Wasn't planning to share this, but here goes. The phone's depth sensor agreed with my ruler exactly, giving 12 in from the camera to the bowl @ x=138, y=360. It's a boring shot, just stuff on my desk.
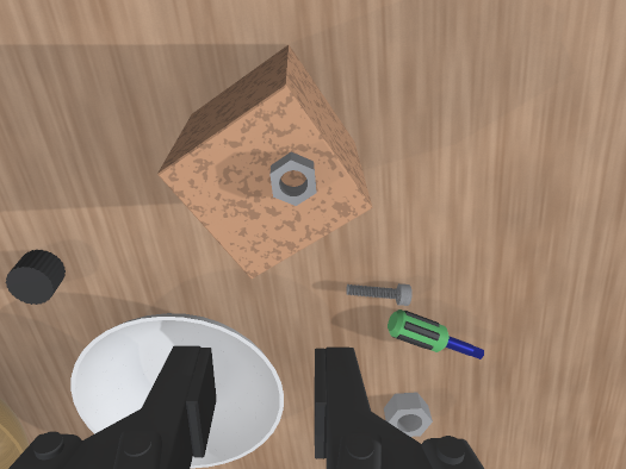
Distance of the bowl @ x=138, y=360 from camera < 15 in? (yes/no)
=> Yes
